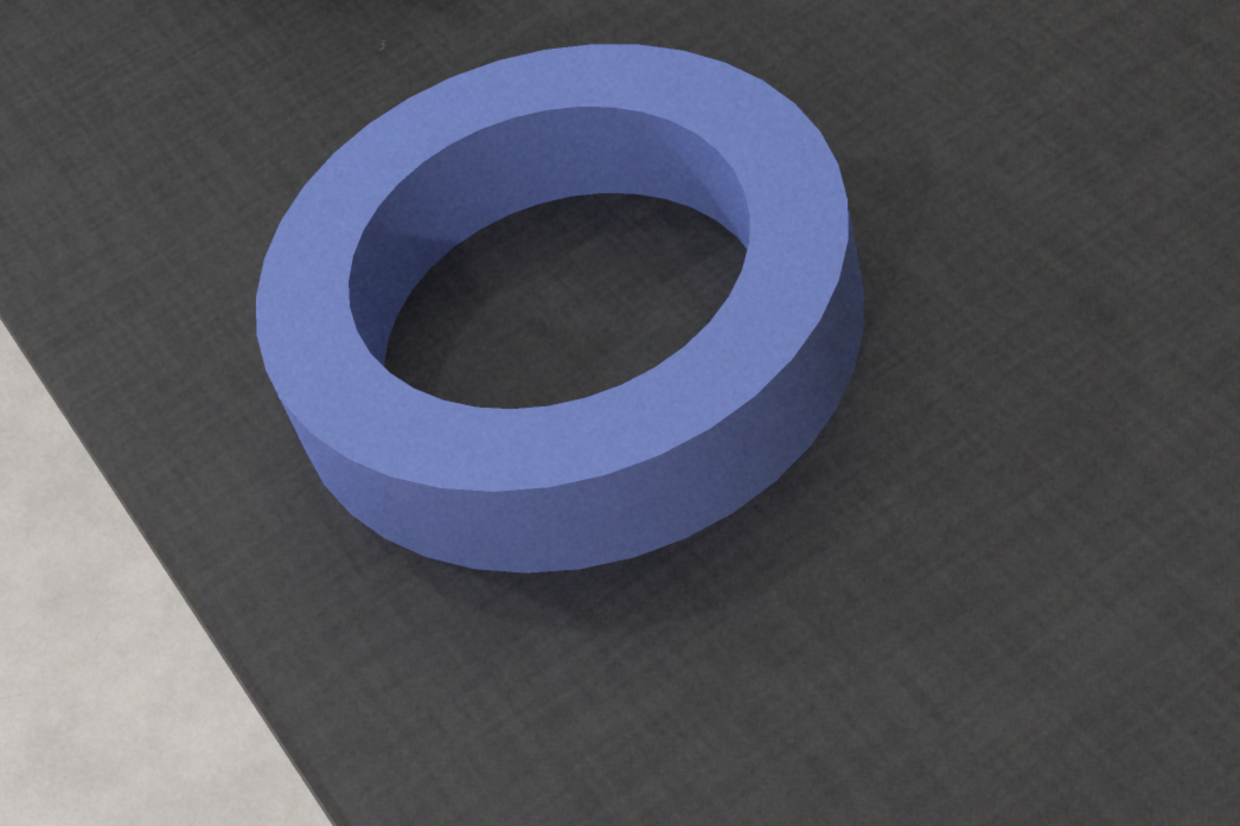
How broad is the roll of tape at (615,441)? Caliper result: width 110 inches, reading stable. About 4.3 inches, going by the photo. Is 110 inches a typo?
